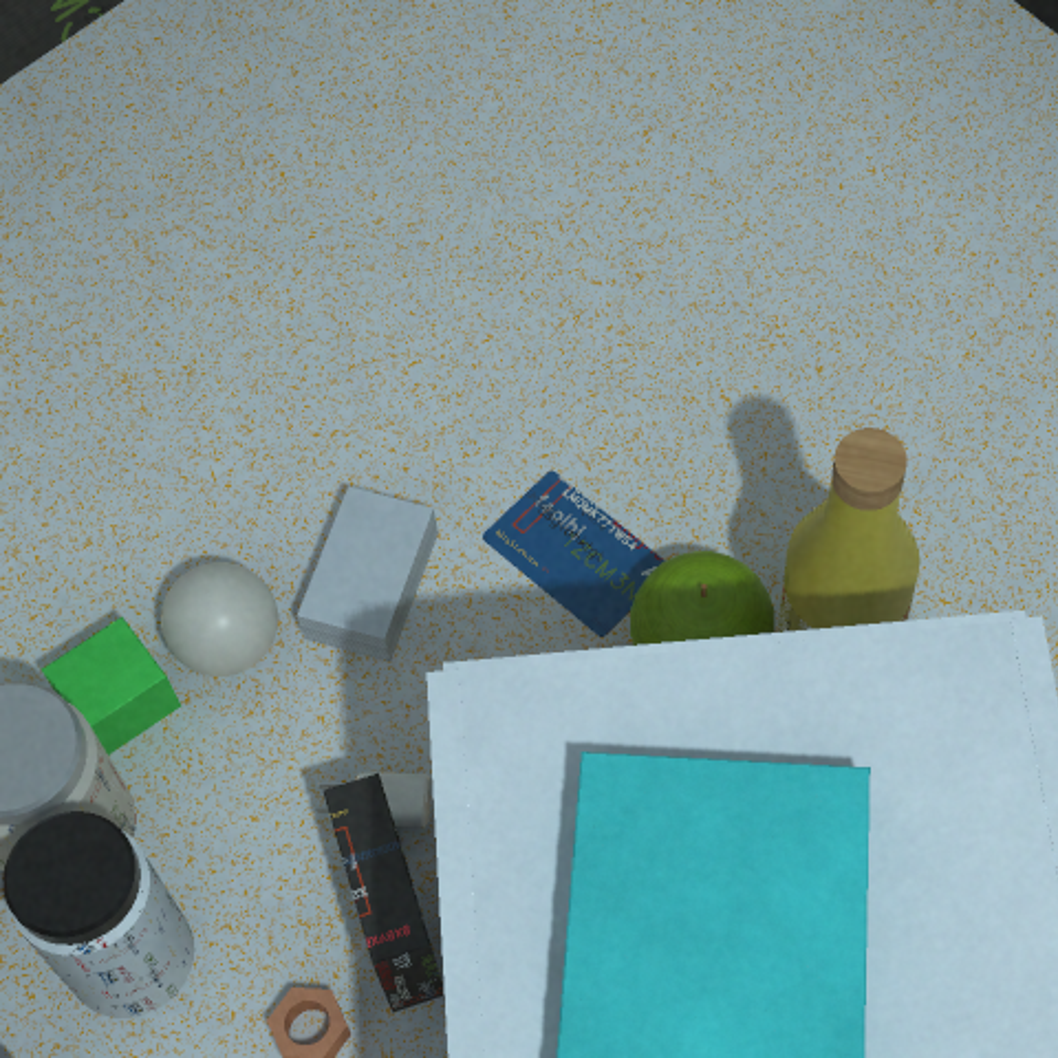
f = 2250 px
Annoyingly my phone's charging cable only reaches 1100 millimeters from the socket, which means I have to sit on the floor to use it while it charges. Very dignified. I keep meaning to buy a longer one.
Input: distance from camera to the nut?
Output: 1042 millimeters.
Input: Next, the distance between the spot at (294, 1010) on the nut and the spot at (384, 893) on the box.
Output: 93 millimeters.
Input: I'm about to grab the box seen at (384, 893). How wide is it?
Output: 25 millimeters.
